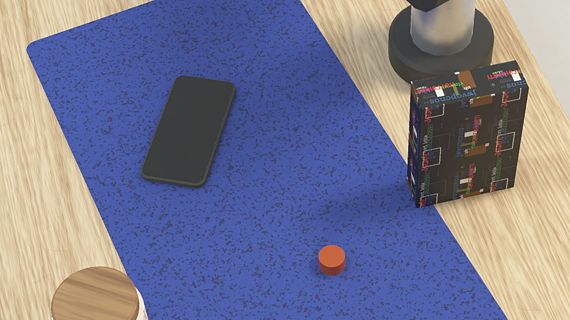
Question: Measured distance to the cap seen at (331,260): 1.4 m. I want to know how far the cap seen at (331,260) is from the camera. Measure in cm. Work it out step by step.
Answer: Distance from the camera ≈ 140.0 cm (from the question)
Answer: 140.0 cm
